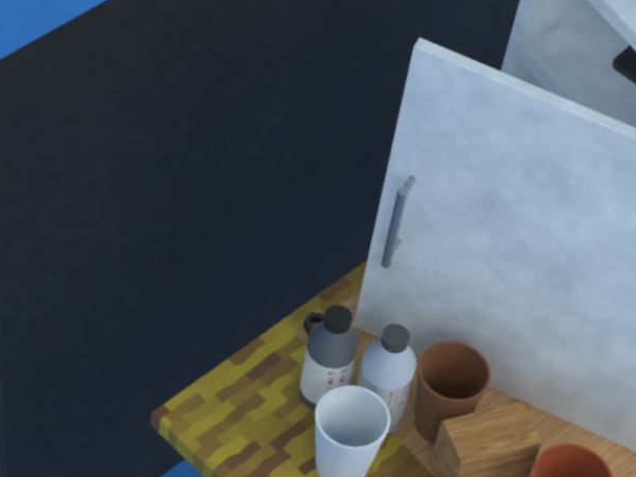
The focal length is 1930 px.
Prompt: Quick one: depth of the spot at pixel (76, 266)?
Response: 7.8 ft

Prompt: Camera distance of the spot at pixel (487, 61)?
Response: 9.4 ft

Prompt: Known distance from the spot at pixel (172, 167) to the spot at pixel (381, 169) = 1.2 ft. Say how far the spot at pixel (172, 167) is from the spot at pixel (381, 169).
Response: 1.2 ft

